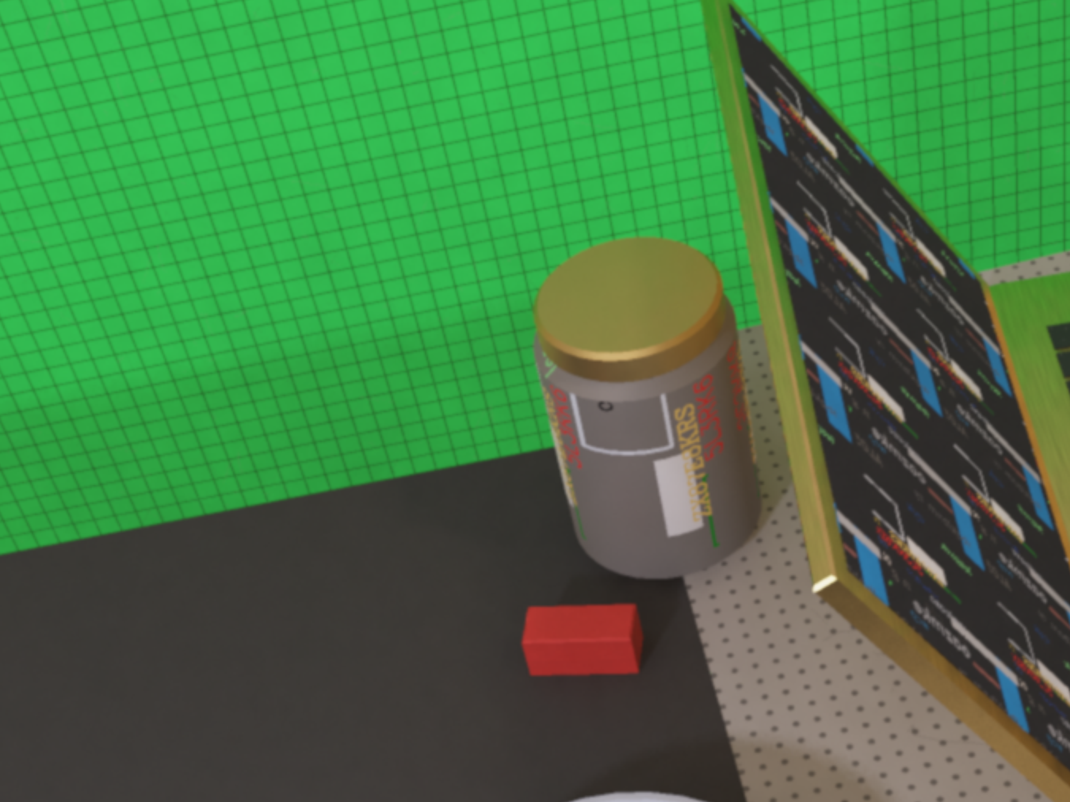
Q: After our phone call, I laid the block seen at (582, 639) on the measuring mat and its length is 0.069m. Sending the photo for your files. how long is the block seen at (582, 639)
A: 0.069m.
